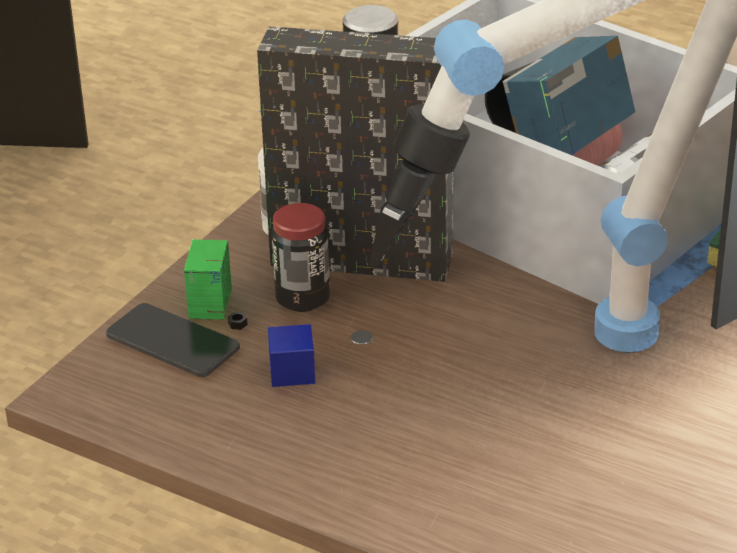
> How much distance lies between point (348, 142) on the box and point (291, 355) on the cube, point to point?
Around 0.26 m.
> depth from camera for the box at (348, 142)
Around 2.07 m.
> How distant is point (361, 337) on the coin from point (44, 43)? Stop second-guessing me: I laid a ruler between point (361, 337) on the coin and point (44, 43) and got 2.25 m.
2.25 m.
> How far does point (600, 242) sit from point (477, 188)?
Around 0.19 m.
